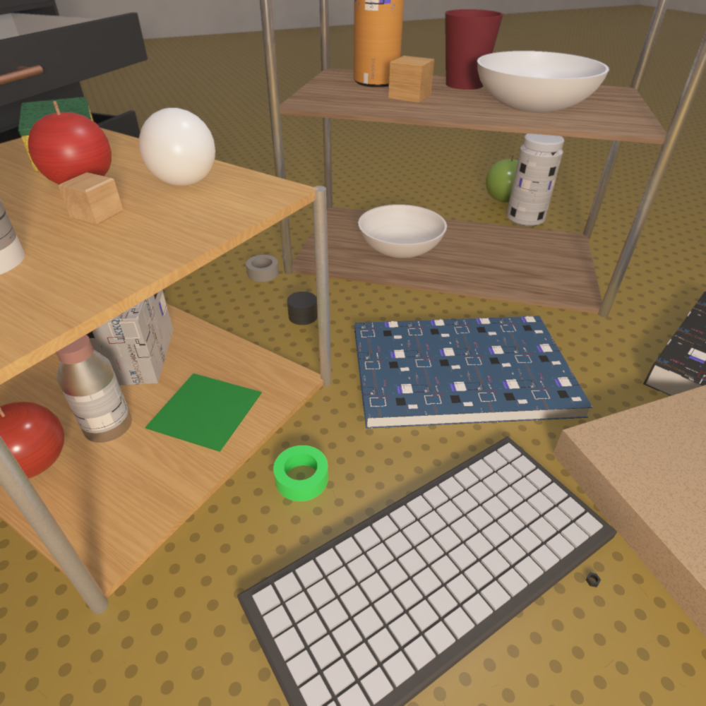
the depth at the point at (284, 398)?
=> 22.9 in
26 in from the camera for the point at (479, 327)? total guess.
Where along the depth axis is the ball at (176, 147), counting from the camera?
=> 16.6 in
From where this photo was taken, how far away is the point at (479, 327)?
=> 26.4 in
